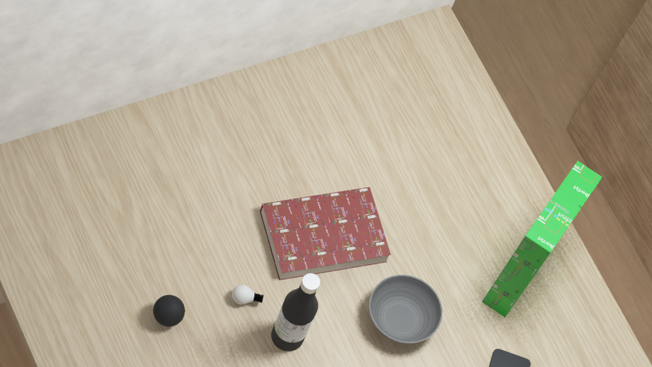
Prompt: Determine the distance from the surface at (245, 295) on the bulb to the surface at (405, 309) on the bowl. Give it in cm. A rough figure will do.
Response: Estimated: 30 cm.

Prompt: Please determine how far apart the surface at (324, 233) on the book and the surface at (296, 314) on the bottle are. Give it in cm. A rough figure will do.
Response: That's roughly 26 cm.

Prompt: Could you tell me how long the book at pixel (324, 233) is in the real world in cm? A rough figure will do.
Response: It's 22 cm long.

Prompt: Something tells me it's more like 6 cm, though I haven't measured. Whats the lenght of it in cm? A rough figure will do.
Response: close to 22 cm

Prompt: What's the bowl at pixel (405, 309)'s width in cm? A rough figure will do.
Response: 13 cm wide.

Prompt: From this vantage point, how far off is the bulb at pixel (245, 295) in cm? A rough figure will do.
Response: I'd say 311 cm.

